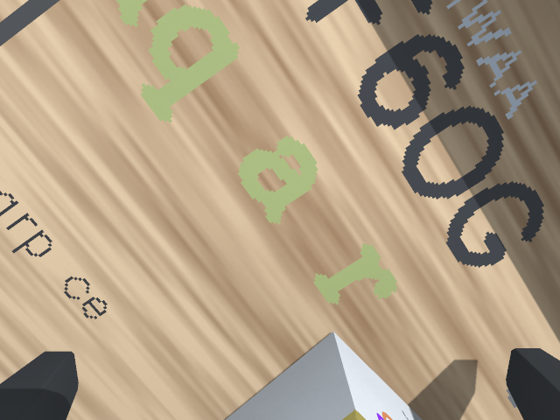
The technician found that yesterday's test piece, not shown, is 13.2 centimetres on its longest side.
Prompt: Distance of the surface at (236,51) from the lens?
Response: 10.2 centimetres

